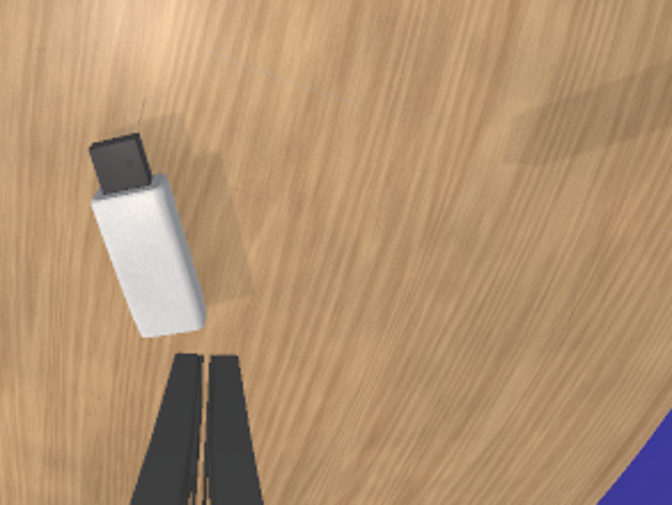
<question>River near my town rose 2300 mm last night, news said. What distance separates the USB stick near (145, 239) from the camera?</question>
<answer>133 mm</answer>
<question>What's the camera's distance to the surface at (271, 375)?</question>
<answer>171 mm</answer>
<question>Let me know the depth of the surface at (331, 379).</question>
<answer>175 mm</answer>
